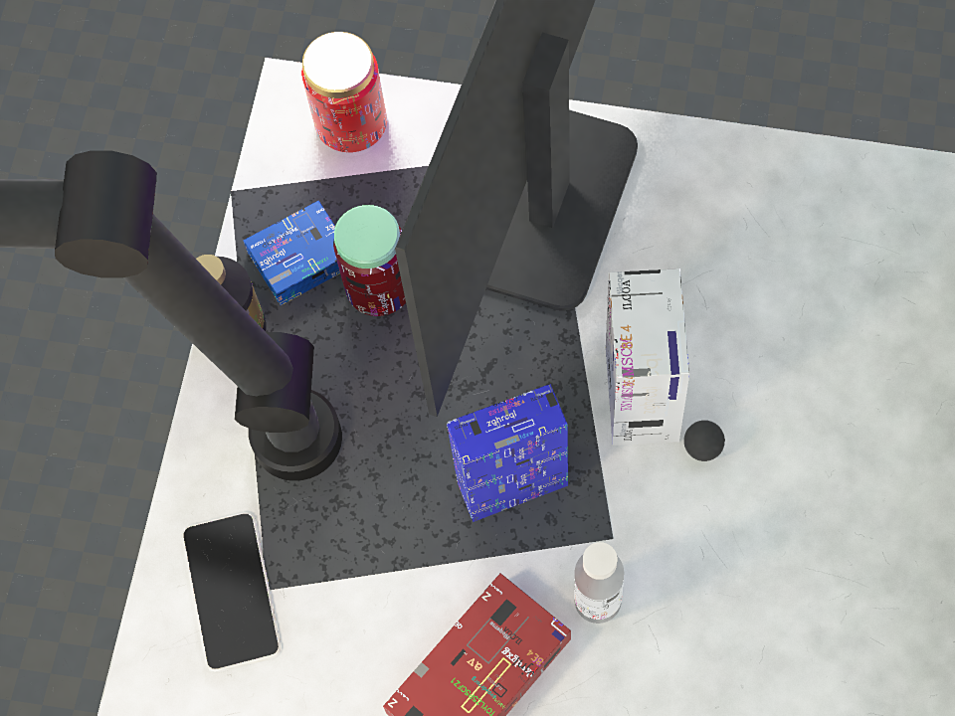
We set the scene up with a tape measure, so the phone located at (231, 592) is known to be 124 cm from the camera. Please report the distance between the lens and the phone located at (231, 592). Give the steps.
Depth = 124.0 cm (given)
So the depth is 124.0 cm.
